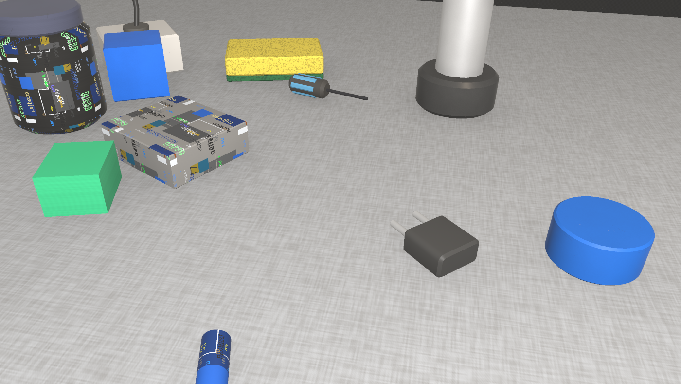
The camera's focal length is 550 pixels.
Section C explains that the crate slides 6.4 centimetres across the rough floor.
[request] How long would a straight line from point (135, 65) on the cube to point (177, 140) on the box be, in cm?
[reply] 15.5 centimetres
